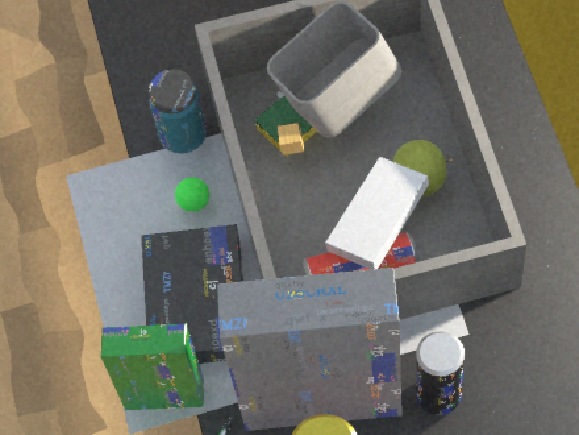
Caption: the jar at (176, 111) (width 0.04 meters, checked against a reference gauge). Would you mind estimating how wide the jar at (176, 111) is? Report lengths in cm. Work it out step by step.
Real size ≈ 4.0 cm, as given
Answer: 4.0 cm
